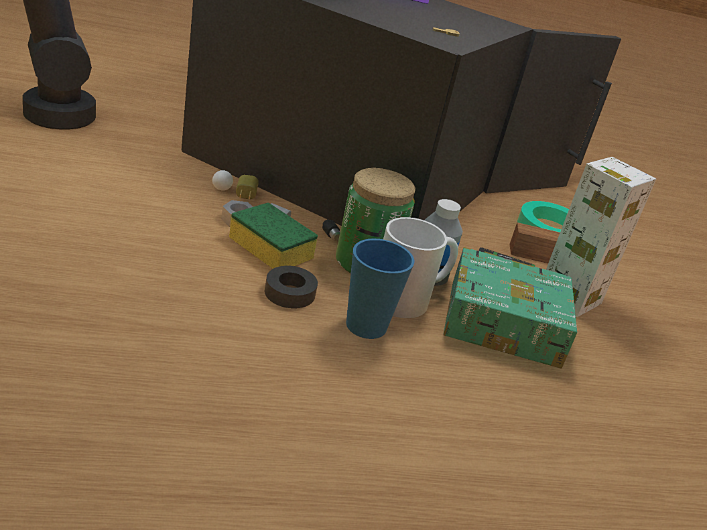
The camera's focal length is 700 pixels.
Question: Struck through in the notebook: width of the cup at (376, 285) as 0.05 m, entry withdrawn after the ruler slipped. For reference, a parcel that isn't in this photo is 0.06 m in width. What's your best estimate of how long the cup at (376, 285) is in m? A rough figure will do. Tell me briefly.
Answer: About 0.11 m, I think.

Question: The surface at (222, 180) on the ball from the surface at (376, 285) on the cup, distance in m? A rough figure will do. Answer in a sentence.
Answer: That's roughly 0.36 m.

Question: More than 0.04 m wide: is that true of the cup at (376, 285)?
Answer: Yes

